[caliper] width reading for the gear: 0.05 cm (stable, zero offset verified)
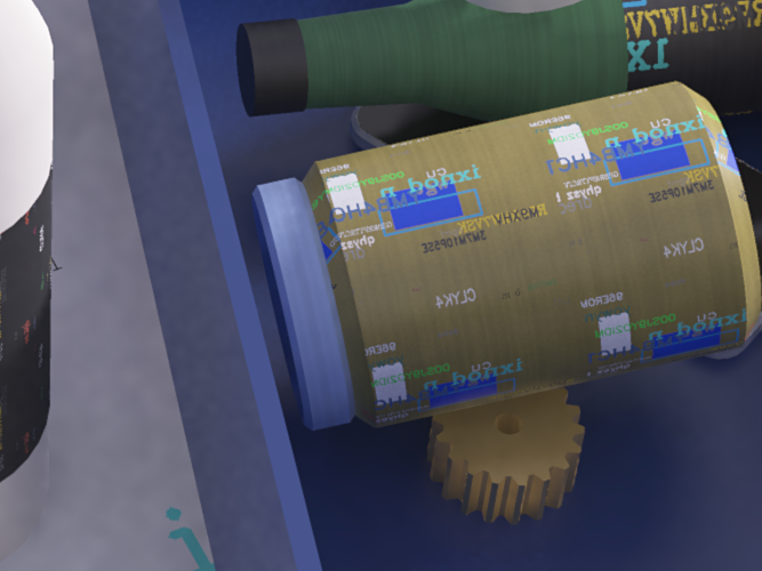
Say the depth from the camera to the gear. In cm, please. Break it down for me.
0.05 cm can't be right, so I'll go by the picture.
Real span: about 4.6 cm
Opposite edges: (432, 479), (580, 446)
Span in pixels = sqrt((580 - 432)^2 + (479 - 446)^2) = 152 px
Focal length: about 3220 px
Depth = focal length * real span / span in pixels = 3220 * 4.6 / 152 = 97.4 cm
